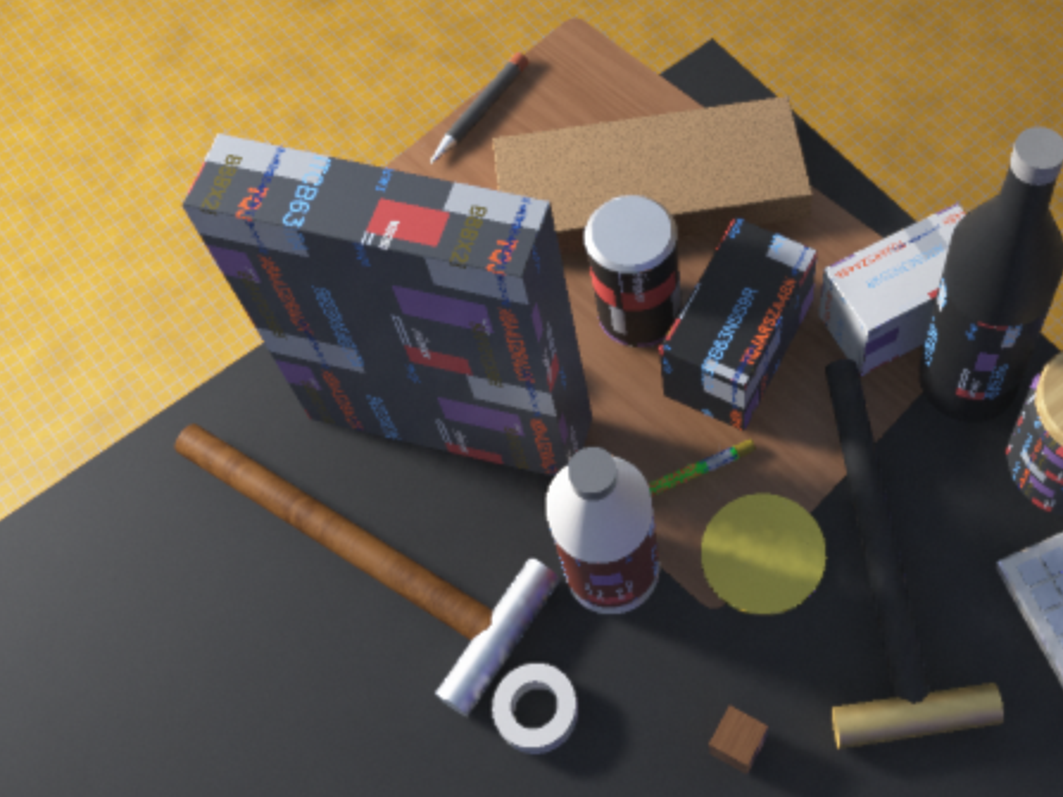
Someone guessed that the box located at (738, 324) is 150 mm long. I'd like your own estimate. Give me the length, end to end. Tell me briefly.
Roughly 143 mm.

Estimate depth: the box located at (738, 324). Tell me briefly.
Close to 1037 mm.

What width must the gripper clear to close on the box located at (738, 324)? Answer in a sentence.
I'd put it at 81 mm.

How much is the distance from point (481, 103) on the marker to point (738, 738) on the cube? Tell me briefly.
Approximately 573 mm.

